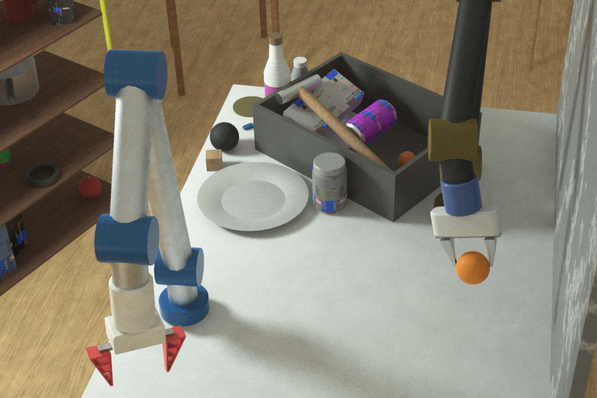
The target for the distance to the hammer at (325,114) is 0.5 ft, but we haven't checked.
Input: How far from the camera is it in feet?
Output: 7.2
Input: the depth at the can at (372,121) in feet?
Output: 7.2
